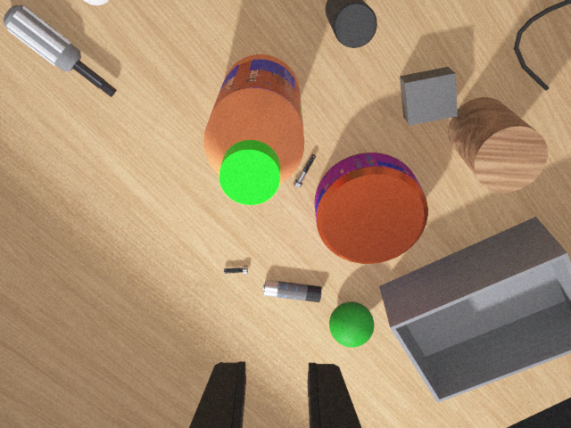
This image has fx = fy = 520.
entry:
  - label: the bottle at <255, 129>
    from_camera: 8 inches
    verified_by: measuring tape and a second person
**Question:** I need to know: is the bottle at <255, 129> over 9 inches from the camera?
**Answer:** Nope

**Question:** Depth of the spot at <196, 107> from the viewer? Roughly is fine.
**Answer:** About 12 inches

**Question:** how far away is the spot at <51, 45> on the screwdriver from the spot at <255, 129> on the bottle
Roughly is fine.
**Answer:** About 5 inches

